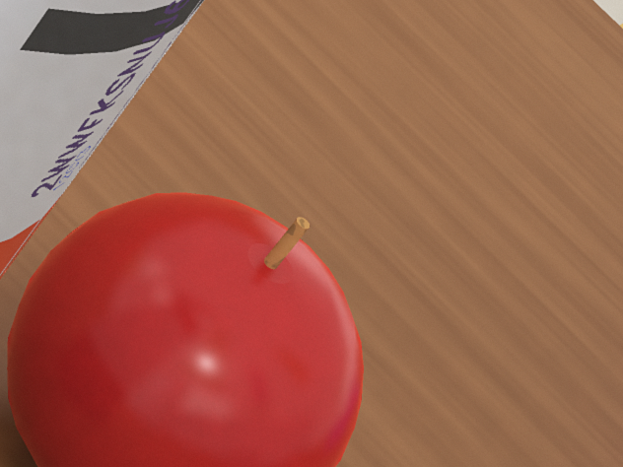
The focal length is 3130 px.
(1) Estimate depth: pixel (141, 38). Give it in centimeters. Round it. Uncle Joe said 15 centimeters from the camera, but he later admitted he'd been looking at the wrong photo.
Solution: 37 centimeters
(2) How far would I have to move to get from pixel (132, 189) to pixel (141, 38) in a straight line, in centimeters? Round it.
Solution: 23 centimeters
